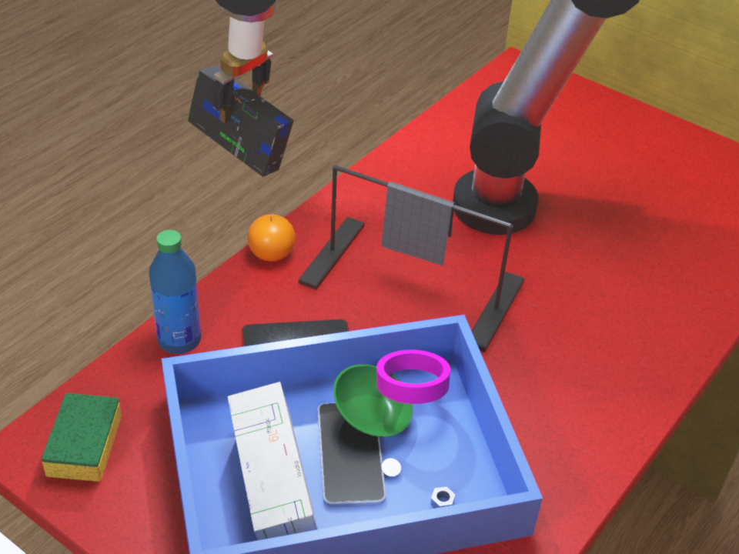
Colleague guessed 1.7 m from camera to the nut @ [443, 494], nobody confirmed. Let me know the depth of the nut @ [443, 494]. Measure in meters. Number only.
1.34

